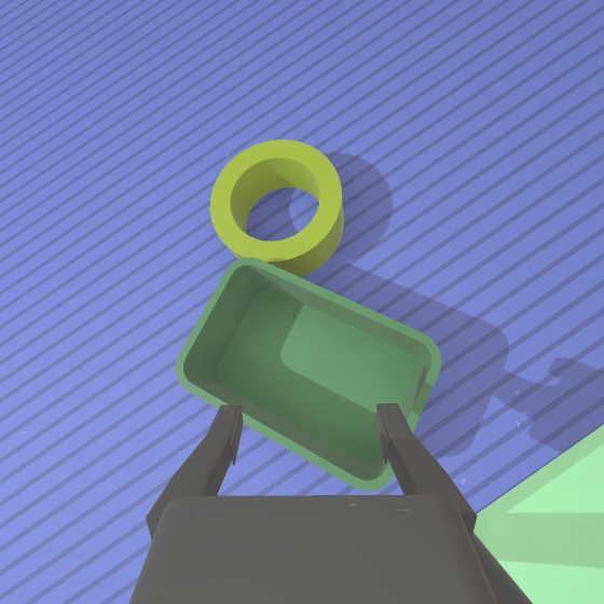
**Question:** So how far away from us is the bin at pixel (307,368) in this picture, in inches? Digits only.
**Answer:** 12.6

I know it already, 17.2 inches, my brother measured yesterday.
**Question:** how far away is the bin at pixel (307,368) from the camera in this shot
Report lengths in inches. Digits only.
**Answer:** 17.2

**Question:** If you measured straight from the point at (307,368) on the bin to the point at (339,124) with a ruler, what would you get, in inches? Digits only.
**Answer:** 13

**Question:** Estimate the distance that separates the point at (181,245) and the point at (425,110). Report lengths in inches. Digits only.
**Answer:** 14.6

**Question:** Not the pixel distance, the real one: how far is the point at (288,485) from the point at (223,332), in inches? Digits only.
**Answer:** 7.2

